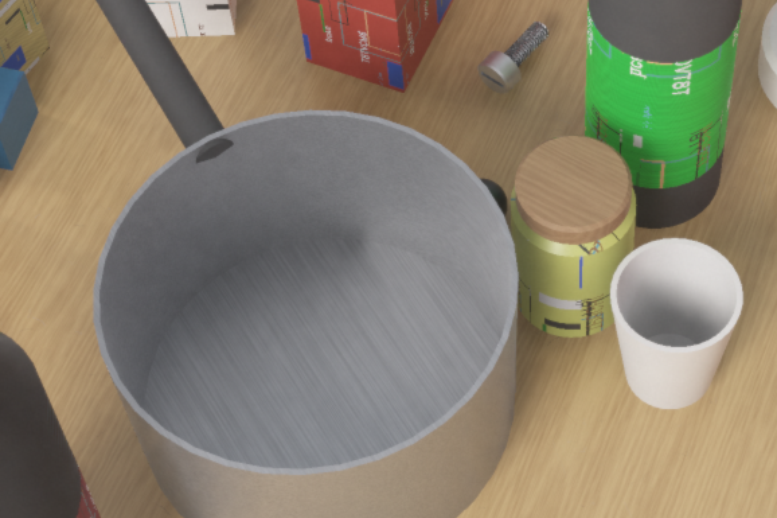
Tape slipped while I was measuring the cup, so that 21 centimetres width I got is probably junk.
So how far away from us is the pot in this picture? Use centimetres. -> ~110.4 cm
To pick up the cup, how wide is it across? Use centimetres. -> ~6.2 cm
